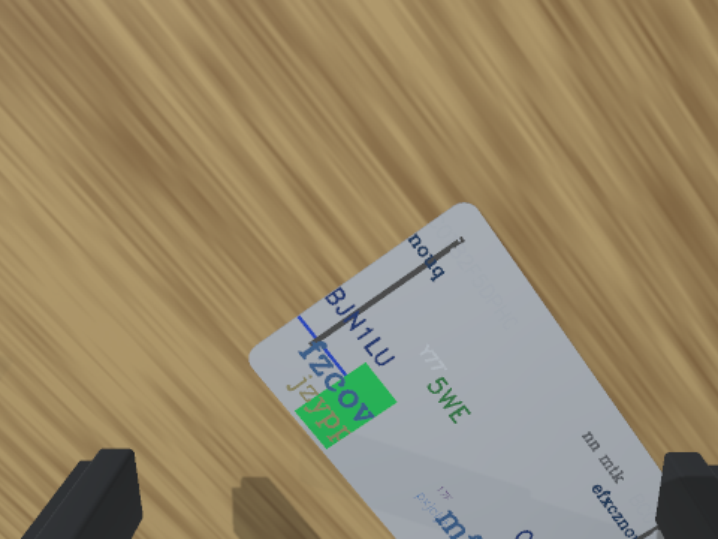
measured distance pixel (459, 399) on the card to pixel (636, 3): 8 cm.
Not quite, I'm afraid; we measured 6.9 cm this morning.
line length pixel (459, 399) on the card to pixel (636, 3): 6.9 cm.
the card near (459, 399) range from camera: 11.8 cm.
